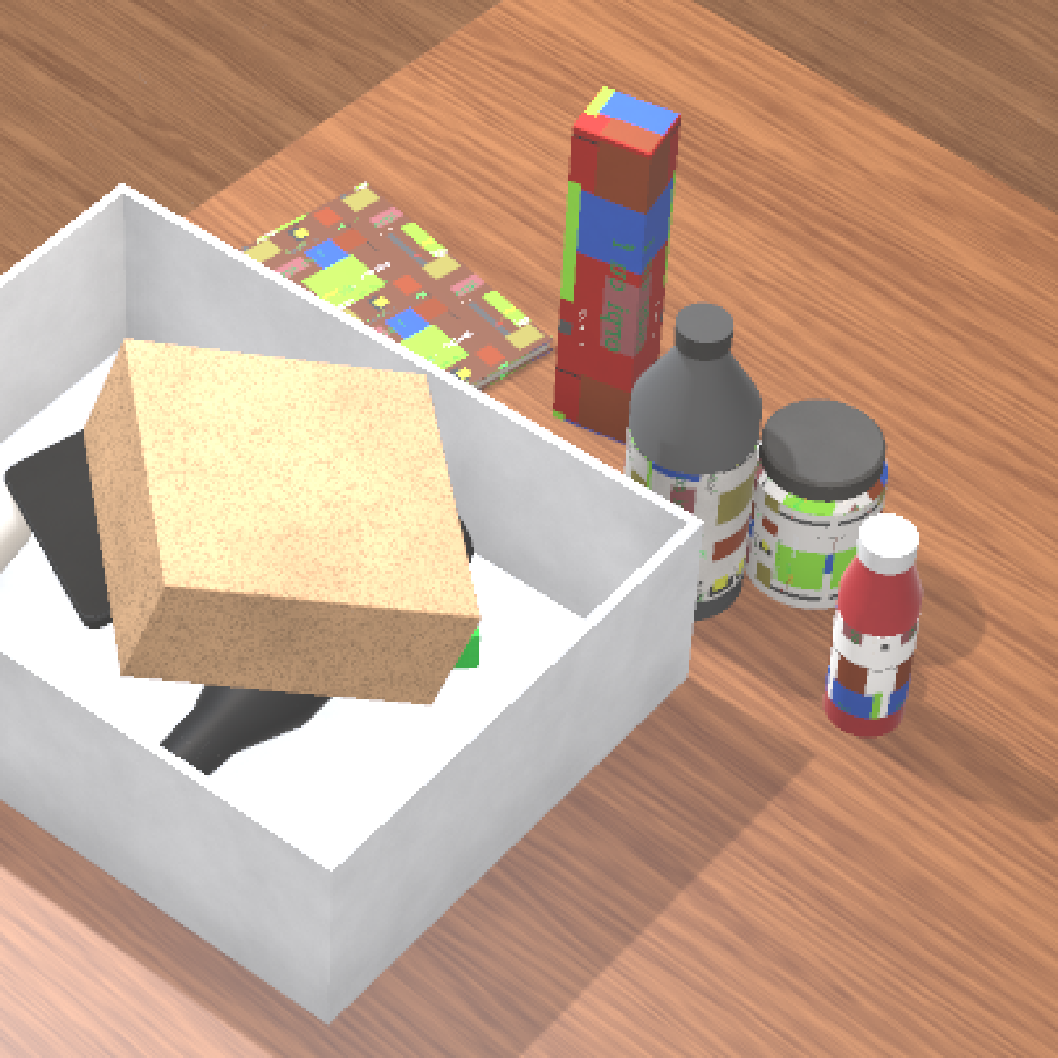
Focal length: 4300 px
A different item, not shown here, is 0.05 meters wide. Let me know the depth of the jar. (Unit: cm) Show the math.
Real size ~ 6.7 cm
Opposite edges: (752, 496), (880, 511)
Apparent size = sqrt((880 - 752)**2 + (511 - 496)**2) = 129 px
Depth = focal length * real size / apparent size = 4300 * 6.7 / 129 = 223.3 cm
